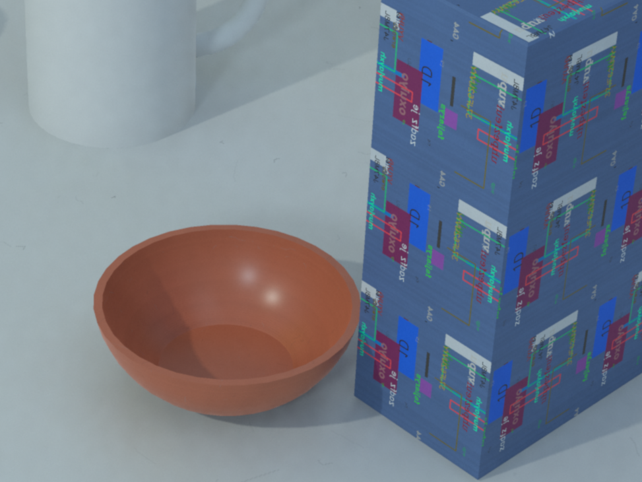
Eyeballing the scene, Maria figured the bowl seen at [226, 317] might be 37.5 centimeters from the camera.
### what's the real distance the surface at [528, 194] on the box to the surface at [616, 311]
about 9.2 centimeters

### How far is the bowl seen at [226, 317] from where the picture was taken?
about 78.2 centimeters

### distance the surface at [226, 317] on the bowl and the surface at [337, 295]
about 4.5 centimeters

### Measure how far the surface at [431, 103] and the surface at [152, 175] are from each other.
about 22.1 centimeters

